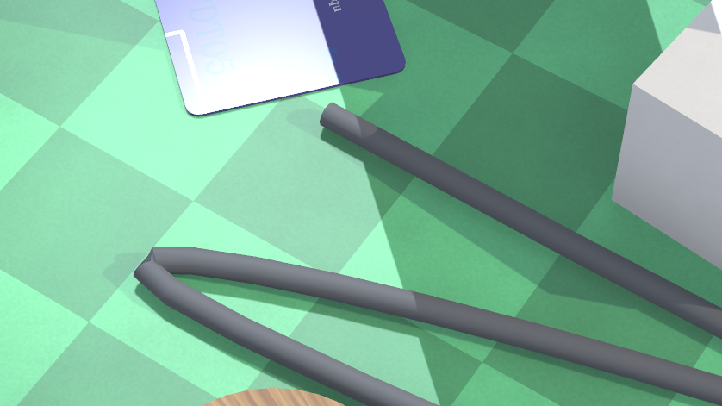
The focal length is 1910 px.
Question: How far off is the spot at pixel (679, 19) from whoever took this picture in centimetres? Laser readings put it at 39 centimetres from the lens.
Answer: The answer is 39 centimetres.

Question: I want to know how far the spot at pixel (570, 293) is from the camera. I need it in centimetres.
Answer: 35 centimetres.

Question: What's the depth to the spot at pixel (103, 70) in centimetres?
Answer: The depth is 38 centimetres.

